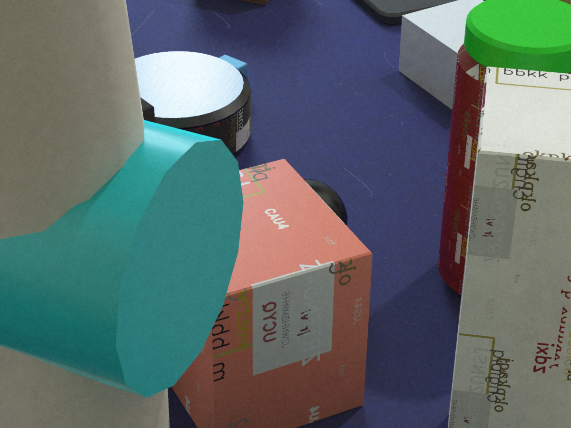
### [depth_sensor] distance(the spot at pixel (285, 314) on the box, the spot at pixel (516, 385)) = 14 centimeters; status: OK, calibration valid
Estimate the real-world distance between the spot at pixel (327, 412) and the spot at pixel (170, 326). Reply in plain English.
Straight line: 28.4 centimeters.

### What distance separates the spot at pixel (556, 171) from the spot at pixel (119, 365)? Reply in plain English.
I get 23 centimeters.

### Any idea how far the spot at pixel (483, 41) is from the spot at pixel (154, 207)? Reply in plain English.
35.8 centimeters

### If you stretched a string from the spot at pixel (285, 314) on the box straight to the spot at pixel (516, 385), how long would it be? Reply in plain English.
14 centimeters

